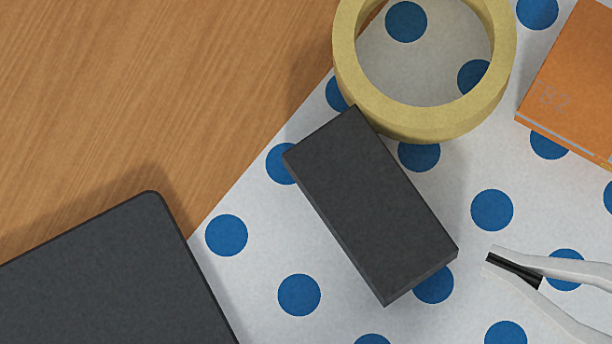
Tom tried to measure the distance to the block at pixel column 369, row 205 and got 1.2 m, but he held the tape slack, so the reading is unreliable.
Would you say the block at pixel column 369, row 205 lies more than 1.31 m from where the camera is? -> Yes.
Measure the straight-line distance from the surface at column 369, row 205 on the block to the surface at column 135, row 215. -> Around 0.13 m.
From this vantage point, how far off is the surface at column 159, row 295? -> Around 1.68 m.
